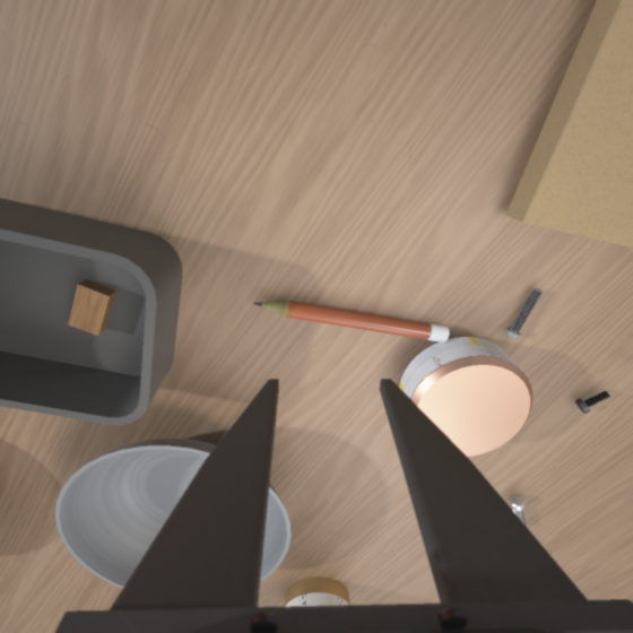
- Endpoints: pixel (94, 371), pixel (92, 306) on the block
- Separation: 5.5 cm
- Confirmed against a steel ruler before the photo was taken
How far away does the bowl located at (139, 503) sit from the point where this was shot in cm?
33 cm

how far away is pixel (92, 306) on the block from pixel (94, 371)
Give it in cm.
5.5 cm

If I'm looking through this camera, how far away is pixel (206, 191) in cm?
22.8 cm

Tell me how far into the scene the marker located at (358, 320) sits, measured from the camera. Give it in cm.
25.4 cm

